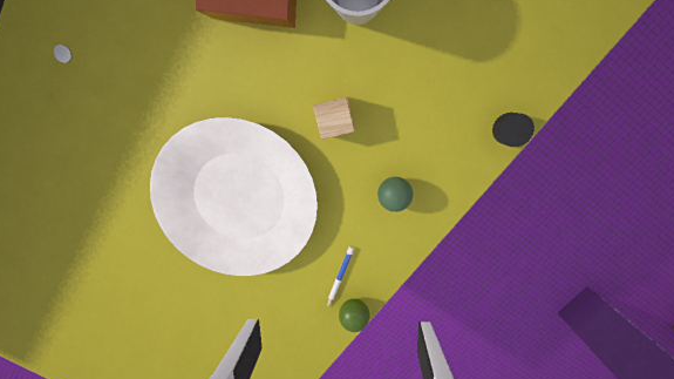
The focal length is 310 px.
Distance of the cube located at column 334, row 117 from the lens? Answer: approx. 0.306m
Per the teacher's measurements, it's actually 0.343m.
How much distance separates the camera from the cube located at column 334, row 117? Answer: 0.343m
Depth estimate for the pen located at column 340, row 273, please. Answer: approx. 0.439m
